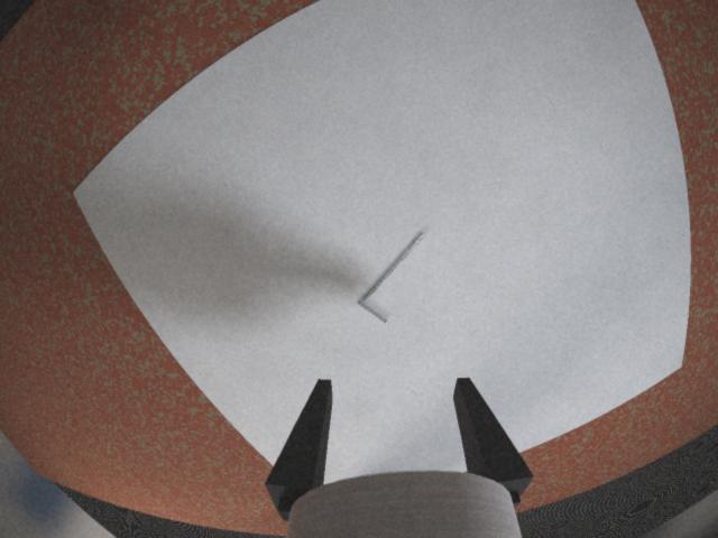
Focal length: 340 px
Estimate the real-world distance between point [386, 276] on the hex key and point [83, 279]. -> About 285 millimeters apart.
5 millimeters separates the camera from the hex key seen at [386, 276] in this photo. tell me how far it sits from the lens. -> Roughly 230 millimeters. The 5 millimeters figure must have the wrong number or unit.
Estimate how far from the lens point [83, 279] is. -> About 254 millimeters.
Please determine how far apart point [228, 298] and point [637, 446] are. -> Around 537 millimeters.
